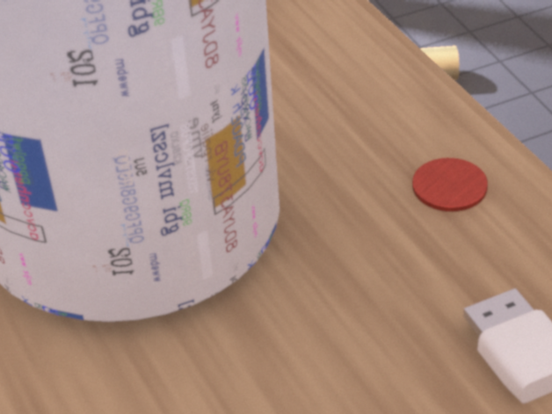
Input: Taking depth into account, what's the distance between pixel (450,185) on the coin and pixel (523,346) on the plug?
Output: 6.2 centimeters.
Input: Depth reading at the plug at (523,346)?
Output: 27.3 centimeters.
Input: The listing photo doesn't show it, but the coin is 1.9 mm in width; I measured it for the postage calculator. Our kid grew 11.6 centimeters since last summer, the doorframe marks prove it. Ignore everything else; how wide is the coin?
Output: About 1.9 centimeters, going by the photo. Is 1.9 mm a typo?
